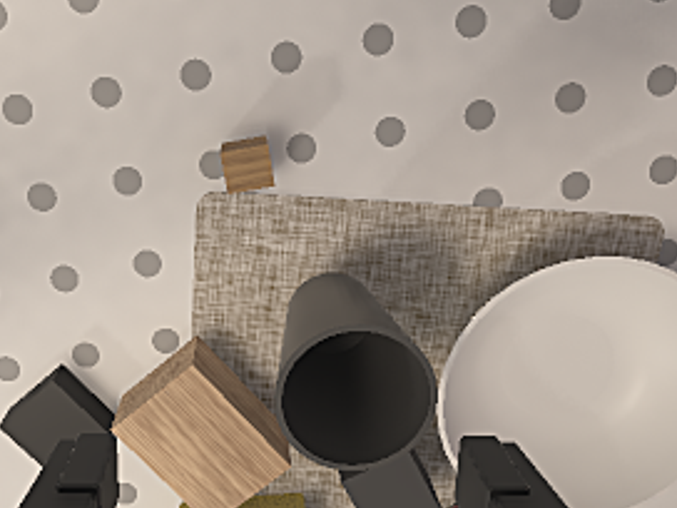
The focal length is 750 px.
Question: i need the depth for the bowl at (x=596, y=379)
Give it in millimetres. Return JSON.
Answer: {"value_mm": 438}

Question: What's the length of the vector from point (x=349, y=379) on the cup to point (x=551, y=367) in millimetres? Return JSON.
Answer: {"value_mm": 120}

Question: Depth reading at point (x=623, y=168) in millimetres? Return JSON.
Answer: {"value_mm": 409}

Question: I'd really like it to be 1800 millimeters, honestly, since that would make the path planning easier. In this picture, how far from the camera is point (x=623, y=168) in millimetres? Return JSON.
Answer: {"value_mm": 409}

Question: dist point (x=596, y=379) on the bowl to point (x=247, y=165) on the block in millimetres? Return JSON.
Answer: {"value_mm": 233}

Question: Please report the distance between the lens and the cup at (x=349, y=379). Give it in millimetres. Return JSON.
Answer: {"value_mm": 389}

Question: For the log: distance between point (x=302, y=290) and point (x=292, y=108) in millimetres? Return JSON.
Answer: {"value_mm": 93}

